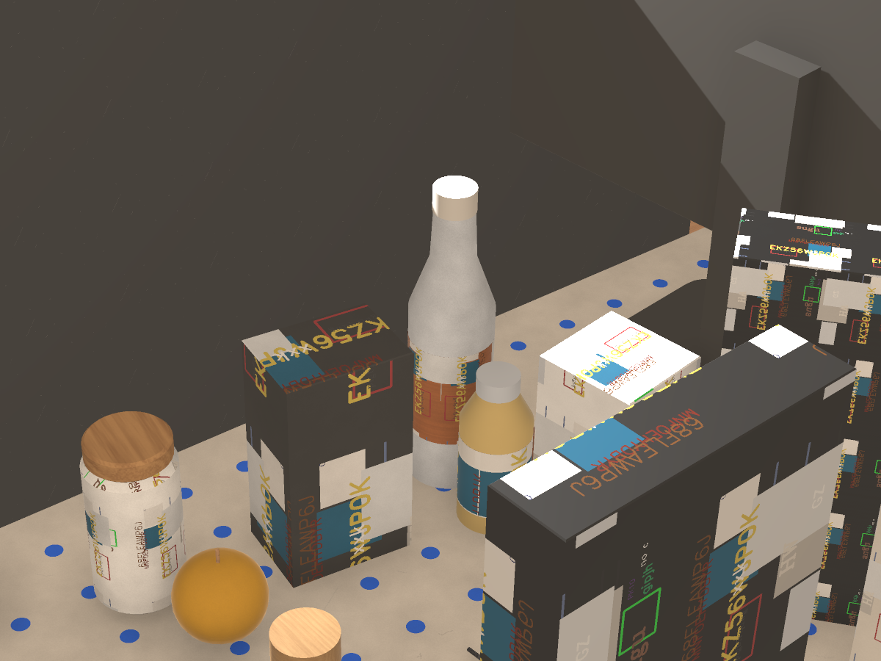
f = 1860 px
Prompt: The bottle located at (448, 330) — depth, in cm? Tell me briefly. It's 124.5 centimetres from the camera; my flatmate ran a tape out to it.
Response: 124.5 centimetres from the camera.

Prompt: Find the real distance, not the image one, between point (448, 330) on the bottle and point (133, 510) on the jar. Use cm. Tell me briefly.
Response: Straight line: 24.4 centimetres.

